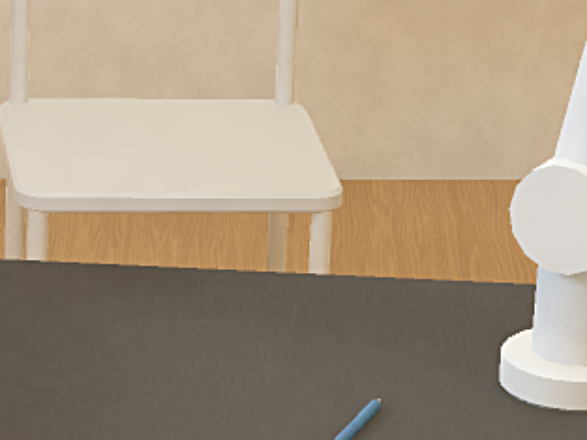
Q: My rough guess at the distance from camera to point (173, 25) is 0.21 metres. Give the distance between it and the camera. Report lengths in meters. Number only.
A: 6.24
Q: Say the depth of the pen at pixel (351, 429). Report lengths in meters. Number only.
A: 3.15
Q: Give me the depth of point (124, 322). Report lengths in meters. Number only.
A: 3.39
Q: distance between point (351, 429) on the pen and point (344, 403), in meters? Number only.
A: 0.08
